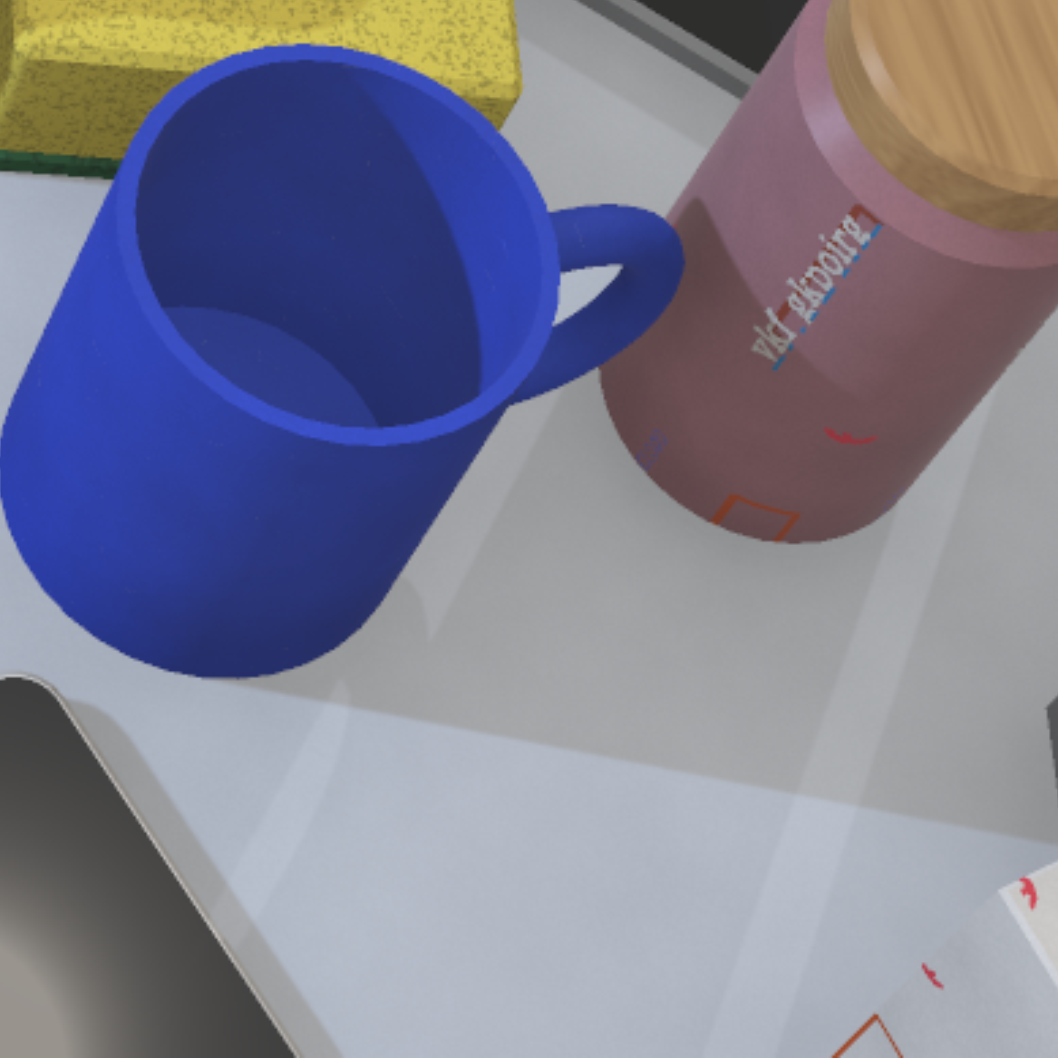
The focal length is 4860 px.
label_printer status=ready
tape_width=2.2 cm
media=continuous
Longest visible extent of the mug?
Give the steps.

Depth ~ 78.4 cm
Edges: (137, 659), (469, 107)
Size in the image = sqrt((469 - 137)**2 + (659 - 107)**2) = 644 px
True size = depth * size in the image / focal length = 78.4 * 644 / 4860 = 10.4 cm
